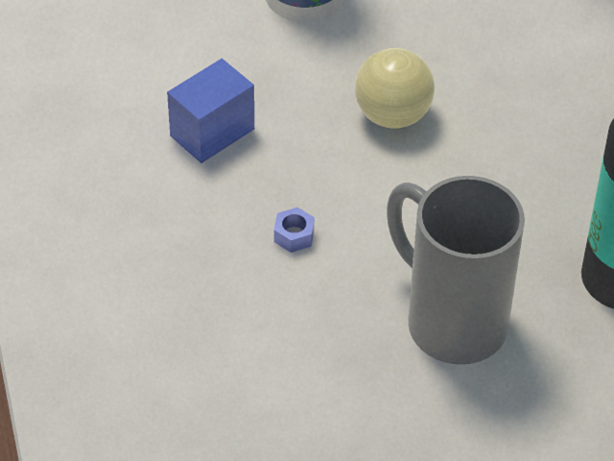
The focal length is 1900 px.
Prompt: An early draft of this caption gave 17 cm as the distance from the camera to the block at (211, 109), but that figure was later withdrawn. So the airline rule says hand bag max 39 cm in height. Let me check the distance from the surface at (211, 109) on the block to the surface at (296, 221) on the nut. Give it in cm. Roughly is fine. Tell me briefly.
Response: Approximately 10 cm.

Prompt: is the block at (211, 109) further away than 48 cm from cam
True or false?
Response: True

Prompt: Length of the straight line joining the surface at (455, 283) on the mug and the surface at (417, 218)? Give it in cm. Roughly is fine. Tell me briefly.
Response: Around 5 cm.

